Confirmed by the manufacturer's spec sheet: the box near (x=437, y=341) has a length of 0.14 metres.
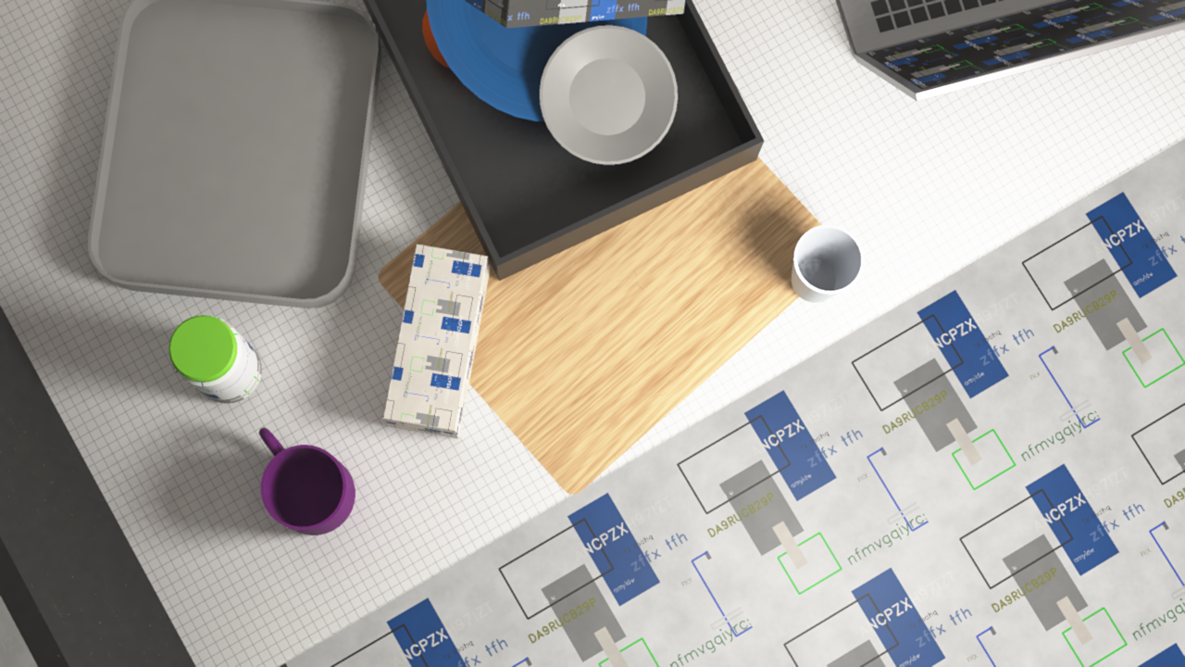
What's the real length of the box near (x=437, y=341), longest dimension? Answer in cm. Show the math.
Actual size = 14.0 cm, as given
No estimate is needed, so the answer is 14.0 cm.
